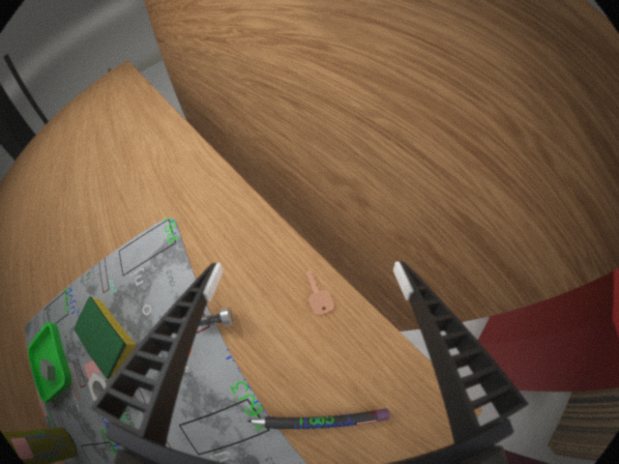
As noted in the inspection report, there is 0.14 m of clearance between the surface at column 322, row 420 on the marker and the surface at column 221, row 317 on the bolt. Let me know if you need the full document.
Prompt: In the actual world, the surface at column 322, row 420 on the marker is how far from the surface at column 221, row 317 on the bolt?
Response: 0.14 m

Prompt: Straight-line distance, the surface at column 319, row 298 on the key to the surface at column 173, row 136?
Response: 0.378 m

